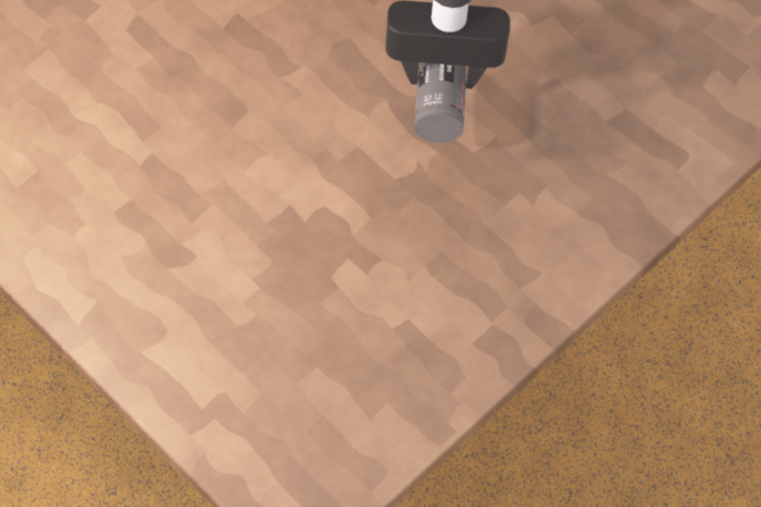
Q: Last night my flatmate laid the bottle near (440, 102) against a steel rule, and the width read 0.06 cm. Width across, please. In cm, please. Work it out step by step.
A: 0.06 cm can't be right, so I'll go by the picture.
Distance ≈ 250.5 cm
Opposite edges: (416, 101), (464, 104)
Span in pixels = √((464 - 416)² + (104 - 101)²) = 48 px
Focal length ≈ 1980 px
Real span = distance × span in pixels / focal length = 250.5 × 48 / 1980 = 6.1 cm
